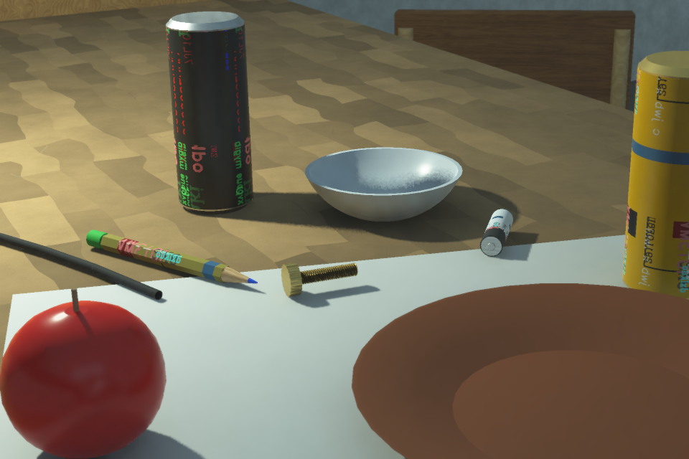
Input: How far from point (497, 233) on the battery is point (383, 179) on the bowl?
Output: The 3D distance between point (383, 179) on the bowl and point (497, 233) on the battery comes to 144 mm.
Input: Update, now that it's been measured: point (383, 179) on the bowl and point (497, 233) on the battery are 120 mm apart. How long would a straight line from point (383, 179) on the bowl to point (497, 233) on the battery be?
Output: The Euclidean distance from point (383, 179) on the bowl to point (497, 233) on the battery measures 120 mm.
